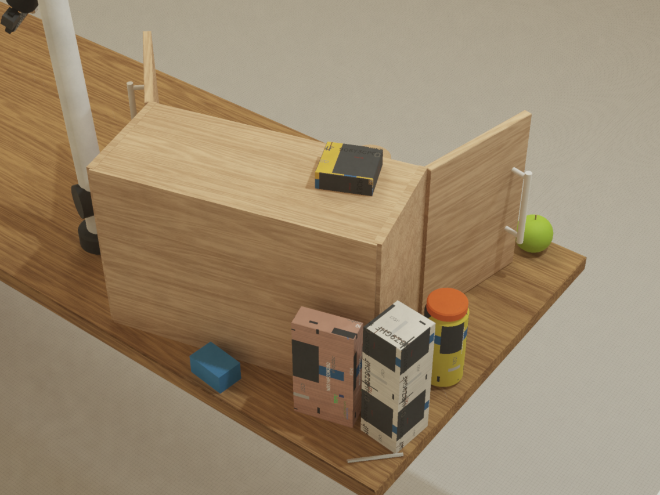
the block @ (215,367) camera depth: 1.7 m
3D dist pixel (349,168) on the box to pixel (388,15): 2.8 m
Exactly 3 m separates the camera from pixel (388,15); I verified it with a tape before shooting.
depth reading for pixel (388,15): 3 m
